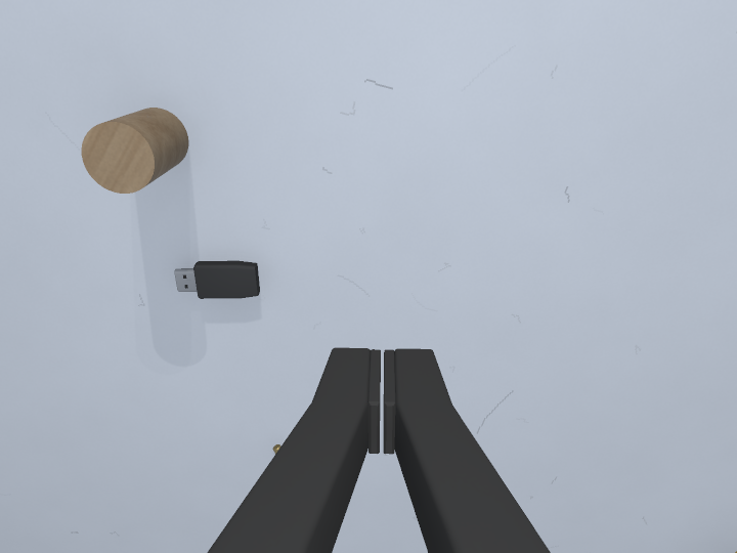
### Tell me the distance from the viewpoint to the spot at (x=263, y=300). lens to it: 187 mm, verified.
187 mm

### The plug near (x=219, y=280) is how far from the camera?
approximately 178 mm

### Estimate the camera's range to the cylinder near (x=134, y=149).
approximately 137 mm

